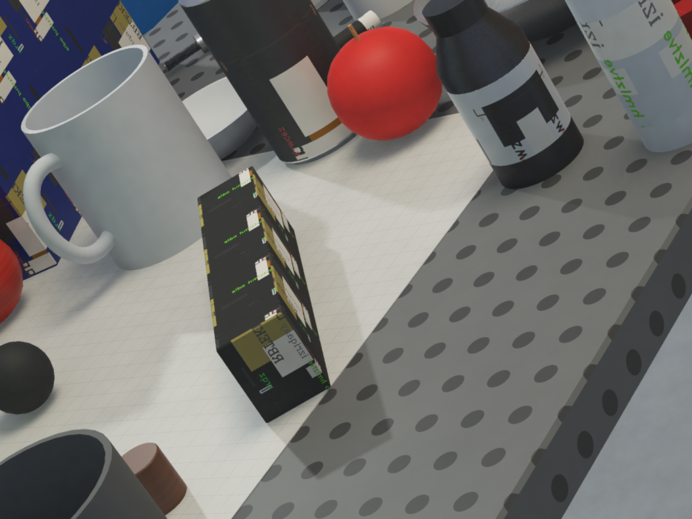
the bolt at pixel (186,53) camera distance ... 147.5 centimetres
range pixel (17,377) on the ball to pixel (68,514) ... 26.5 centimetres
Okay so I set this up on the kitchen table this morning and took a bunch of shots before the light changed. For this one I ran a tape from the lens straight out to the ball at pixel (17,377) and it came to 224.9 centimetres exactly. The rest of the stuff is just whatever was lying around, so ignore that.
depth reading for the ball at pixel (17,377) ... 224.9 centimetres
